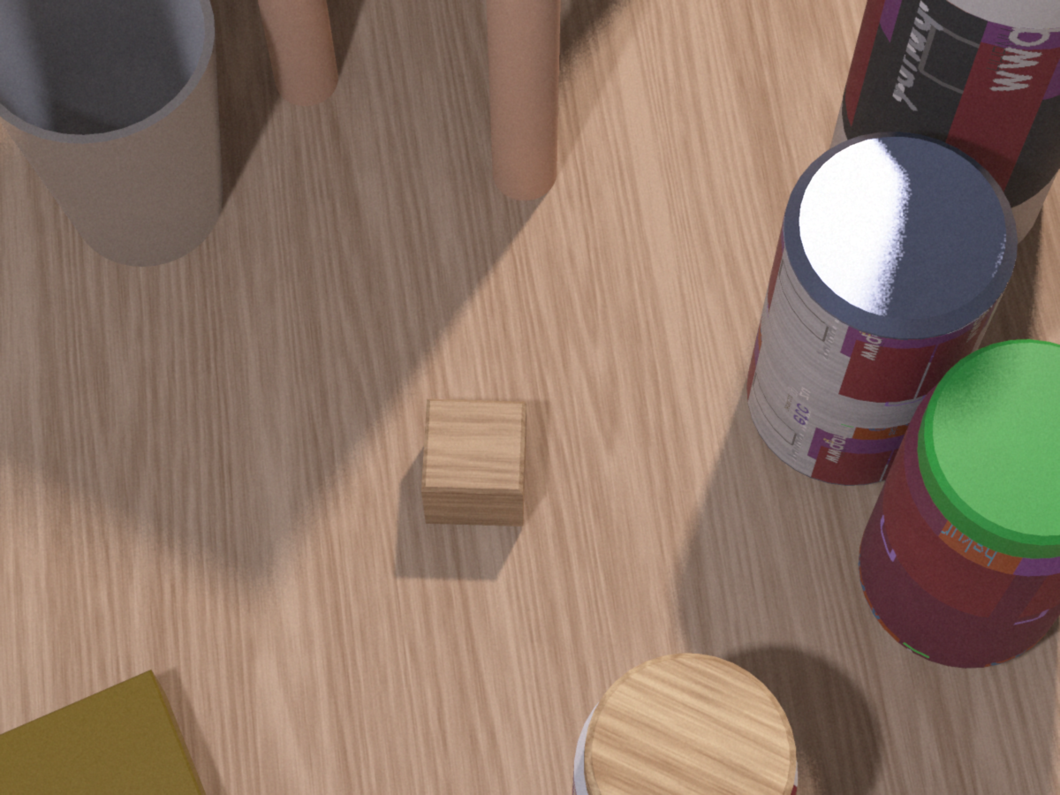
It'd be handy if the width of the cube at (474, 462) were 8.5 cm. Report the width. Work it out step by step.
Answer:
Distance ≈ 66.5 cm
Opposite edges: (423, 461), (524, 464)
Size in pixels = sqrt((524 - 423)^2 + (464 - 461)^2) = 101 px
Focal length ≈ 2120 px
Physical size = distance * size in pixels / focal length = 66.5 * 101 / 2120 = 3.2 cm
